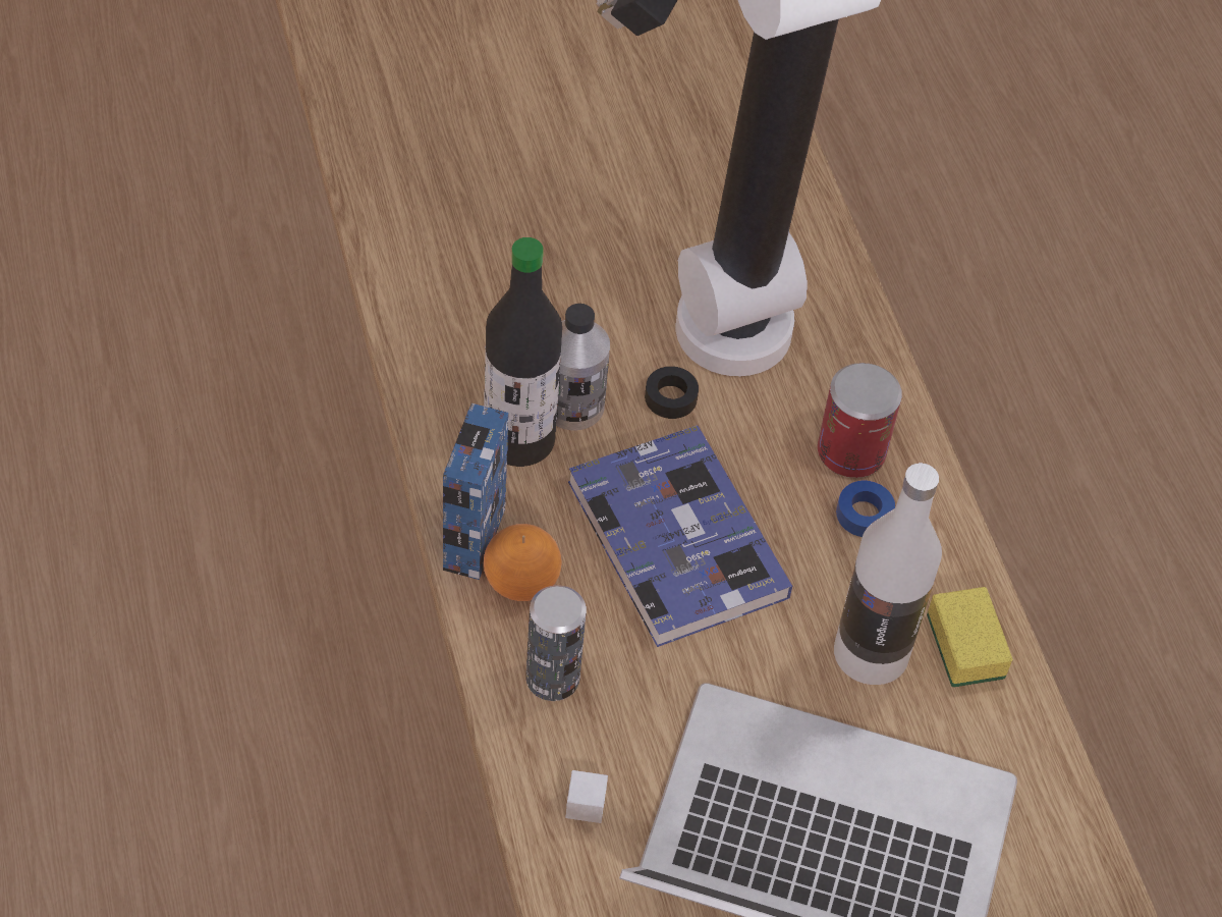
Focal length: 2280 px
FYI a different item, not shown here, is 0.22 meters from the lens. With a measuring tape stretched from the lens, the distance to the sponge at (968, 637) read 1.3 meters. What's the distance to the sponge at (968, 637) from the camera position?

1.3 meters.

